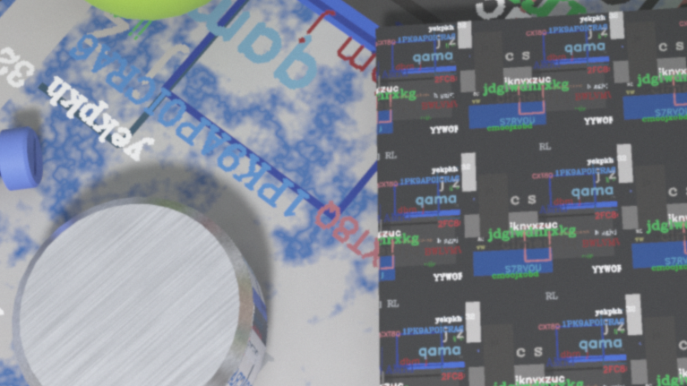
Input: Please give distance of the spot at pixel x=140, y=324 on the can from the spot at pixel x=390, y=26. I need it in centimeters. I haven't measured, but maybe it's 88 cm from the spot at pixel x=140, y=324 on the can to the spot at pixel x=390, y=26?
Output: 14.4
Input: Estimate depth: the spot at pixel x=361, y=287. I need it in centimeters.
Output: 69.4
